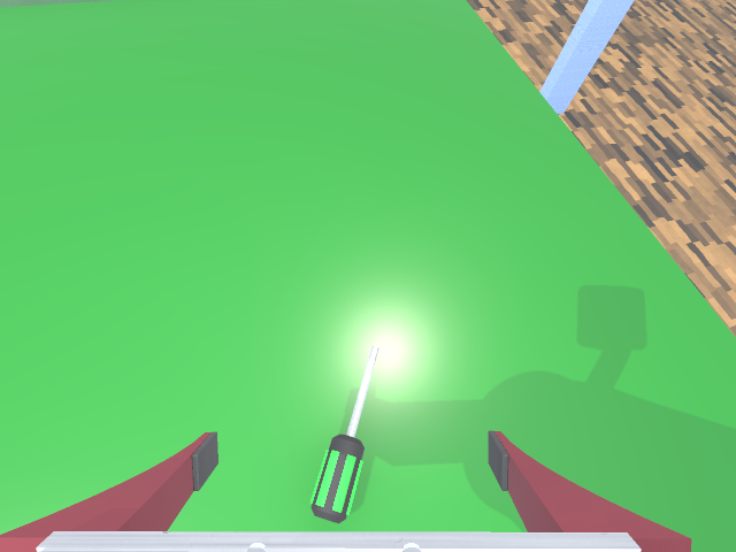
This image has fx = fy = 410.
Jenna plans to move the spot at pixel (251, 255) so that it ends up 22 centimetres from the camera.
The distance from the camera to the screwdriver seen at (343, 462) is 22.1 centimetres.
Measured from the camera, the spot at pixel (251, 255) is 30.3 centimetres away.
